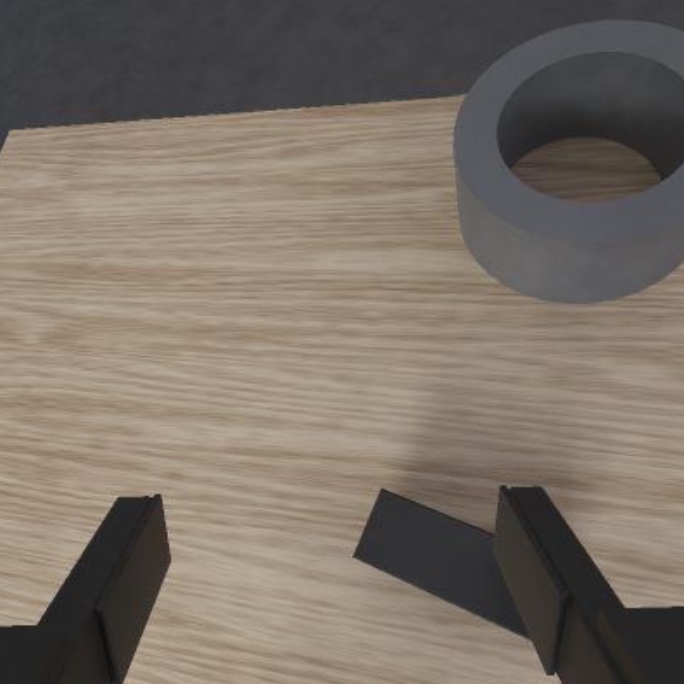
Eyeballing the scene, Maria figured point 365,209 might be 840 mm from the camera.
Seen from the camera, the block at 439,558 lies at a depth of 192 mm.
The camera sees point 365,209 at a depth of 304 mm.
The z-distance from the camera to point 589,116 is 277 mm.
